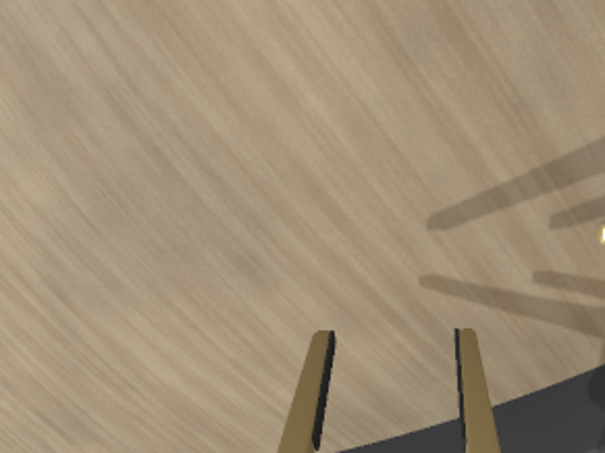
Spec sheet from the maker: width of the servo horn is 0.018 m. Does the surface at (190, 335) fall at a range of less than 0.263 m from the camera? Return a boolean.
True

